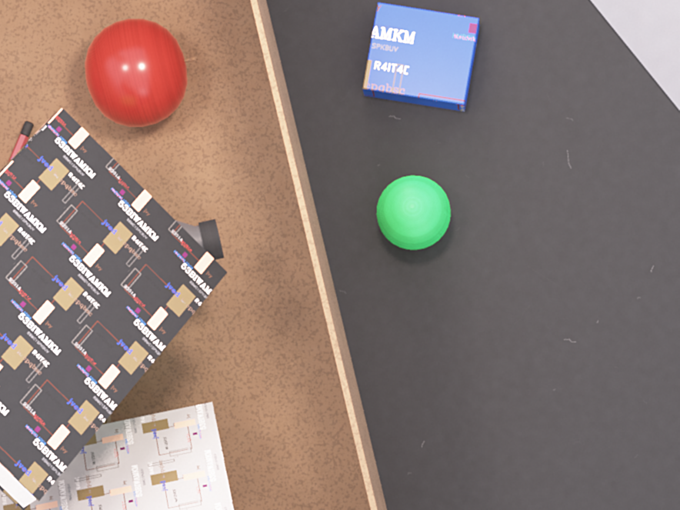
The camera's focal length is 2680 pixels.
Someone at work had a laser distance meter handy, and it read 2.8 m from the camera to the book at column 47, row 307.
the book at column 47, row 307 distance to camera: 2.8 m
